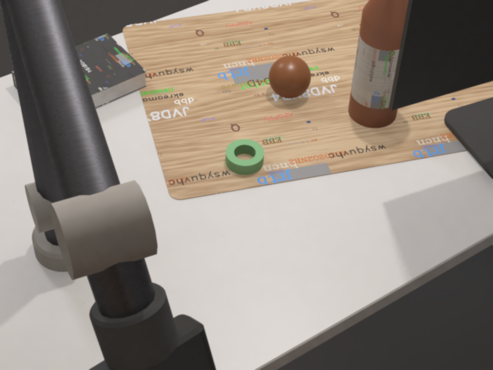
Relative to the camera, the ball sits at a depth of 1.45 m.
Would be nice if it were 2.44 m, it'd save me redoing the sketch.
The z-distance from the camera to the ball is 1.45 m.
